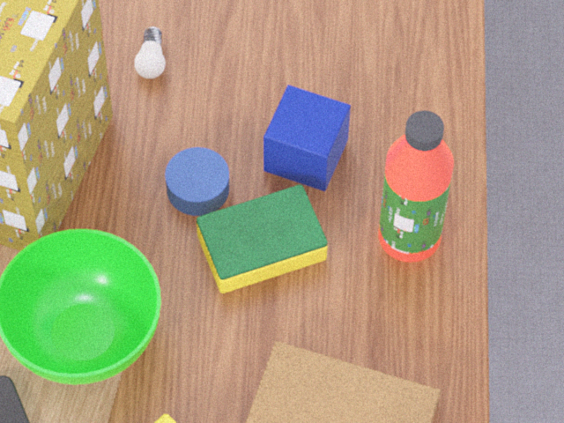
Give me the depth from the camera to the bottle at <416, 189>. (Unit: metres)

1.48 m

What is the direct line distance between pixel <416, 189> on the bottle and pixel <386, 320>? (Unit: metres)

0.13 m

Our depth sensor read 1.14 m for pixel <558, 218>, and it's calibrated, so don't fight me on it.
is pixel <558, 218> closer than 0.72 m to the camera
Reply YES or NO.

NO

